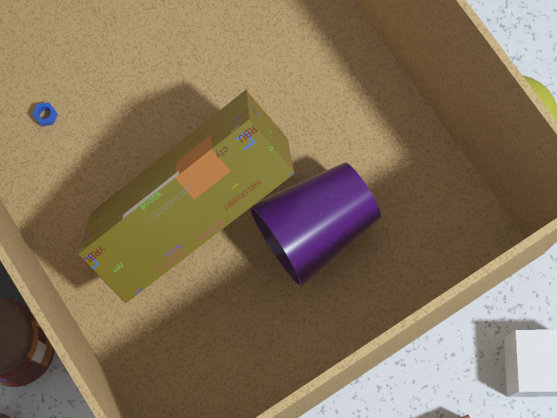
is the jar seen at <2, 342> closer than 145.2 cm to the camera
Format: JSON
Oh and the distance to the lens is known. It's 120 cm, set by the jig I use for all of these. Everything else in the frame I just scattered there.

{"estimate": true}

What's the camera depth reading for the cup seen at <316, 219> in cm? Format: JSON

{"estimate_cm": 125}

